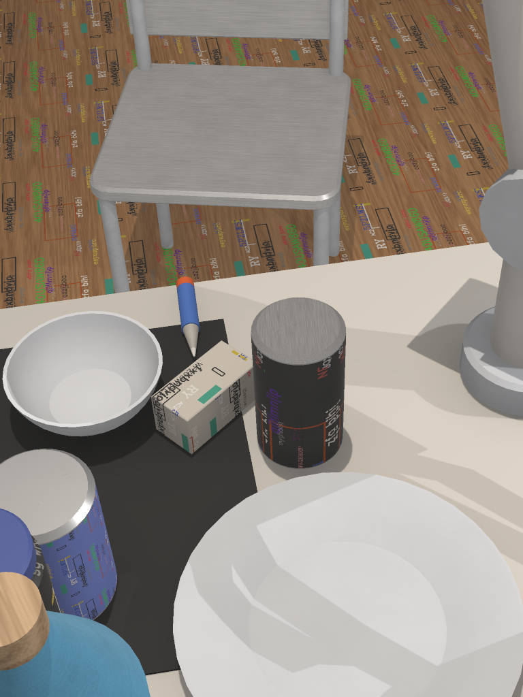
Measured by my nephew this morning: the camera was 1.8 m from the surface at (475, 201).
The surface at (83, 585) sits 0.486 m from the camera.
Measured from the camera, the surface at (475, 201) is 1.8 m away.
